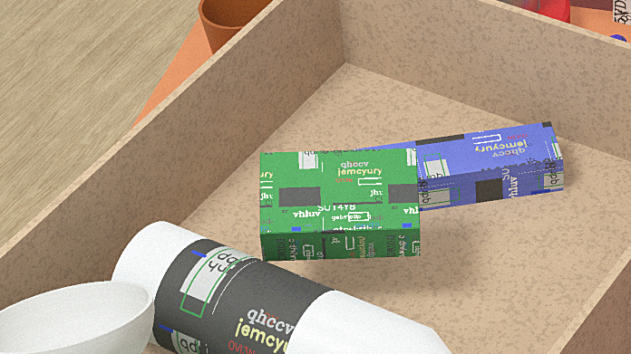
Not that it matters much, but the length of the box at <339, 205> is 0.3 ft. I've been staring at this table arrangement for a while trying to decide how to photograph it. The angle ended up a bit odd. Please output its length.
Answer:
I'll go with the given 0.3 ft.
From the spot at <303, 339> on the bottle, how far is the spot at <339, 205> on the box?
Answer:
It comes to 0.3 ft.
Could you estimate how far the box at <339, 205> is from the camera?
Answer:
That's 3.7 ft.
